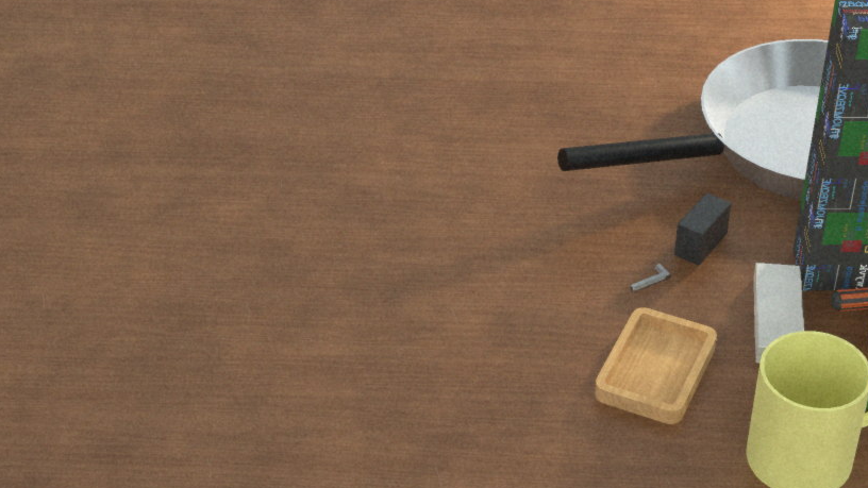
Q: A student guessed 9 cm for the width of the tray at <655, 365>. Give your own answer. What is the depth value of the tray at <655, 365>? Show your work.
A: True span ≈ 8.1 cm
Edge pixels: (615, 345), (697, 384)
Span in the image = sqrt((697 - 615)^2 + (384 - 345)^2) = 91 px
Focal length ≈ 1570 px
Depth = focal length * true span / span in the image = 1570 * 8.1 / 91 = 139.7 cm
